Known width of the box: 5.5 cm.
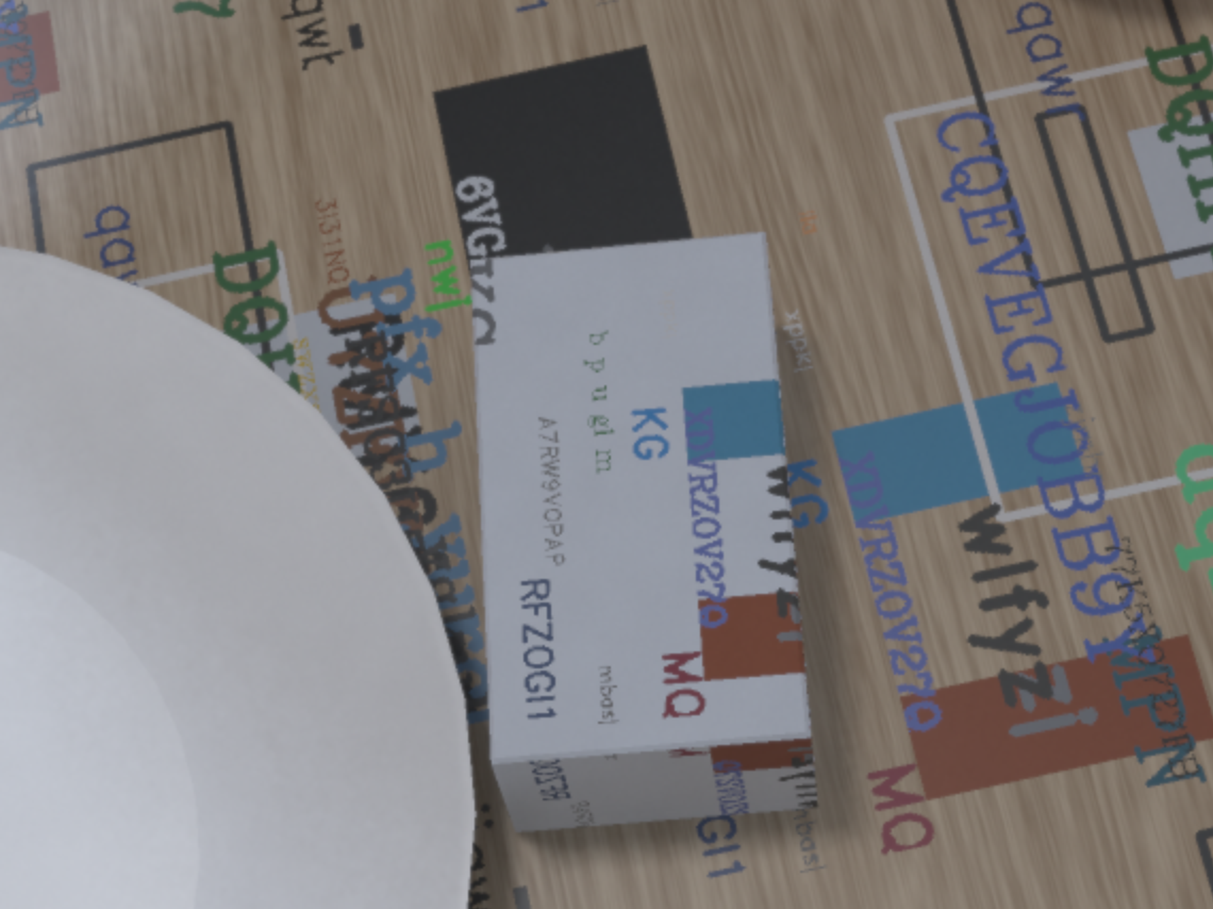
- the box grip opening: 5.5 cm
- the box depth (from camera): 56.5 cm
